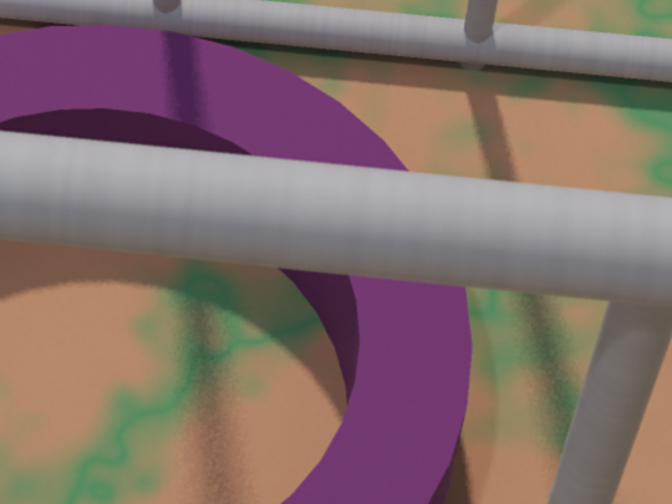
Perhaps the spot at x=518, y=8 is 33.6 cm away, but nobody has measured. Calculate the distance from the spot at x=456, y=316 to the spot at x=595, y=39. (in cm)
6.9
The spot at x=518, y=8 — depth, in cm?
39.6
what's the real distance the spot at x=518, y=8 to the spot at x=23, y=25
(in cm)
8.1
